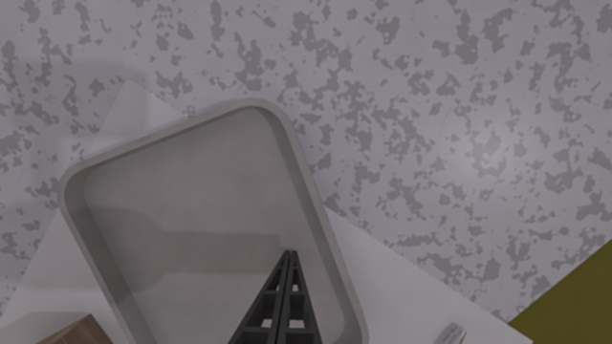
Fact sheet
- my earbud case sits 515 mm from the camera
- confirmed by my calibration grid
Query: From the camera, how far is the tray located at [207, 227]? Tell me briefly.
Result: 177 mm.
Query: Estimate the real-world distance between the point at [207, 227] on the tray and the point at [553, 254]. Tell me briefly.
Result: Close to 237 mm.
